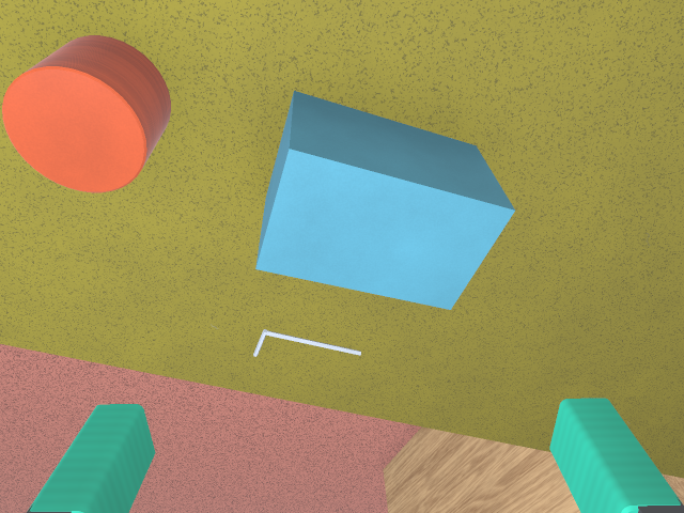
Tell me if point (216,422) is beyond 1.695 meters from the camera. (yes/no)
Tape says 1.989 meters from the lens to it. yes
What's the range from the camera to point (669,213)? 0.35 meters
